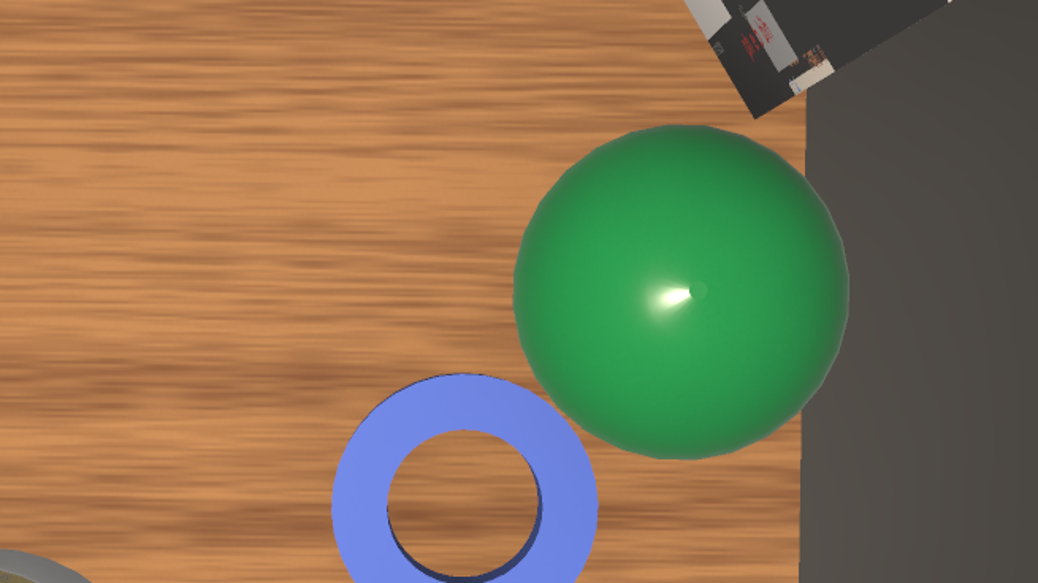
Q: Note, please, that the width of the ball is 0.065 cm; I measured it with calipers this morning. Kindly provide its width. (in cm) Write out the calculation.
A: 0.065 cm can't be right, so I'll go by the picture.
Distance from the camera: about 53.0 cm
Edges: (514, 293), (848, 293)
Span in the image = 848 - 514 = 334 px
Focal length: about 2720 px
Real span = distance from the camera * span in the image / focal length = 53.0 * 334 / 2720 = 6.5 cm
